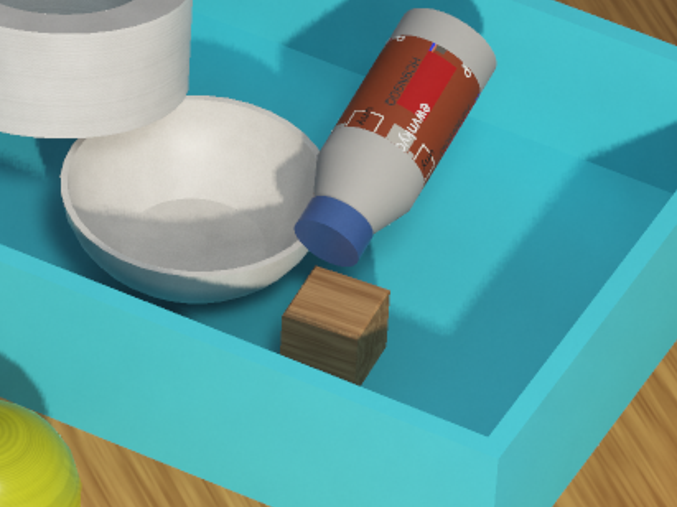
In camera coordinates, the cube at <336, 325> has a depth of 10.3ft.
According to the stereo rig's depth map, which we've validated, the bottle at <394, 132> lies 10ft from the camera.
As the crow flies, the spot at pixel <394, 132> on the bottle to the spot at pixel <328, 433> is 0.5ft.
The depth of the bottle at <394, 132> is 10ft.
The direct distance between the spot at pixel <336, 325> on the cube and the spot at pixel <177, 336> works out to 0.3ft.
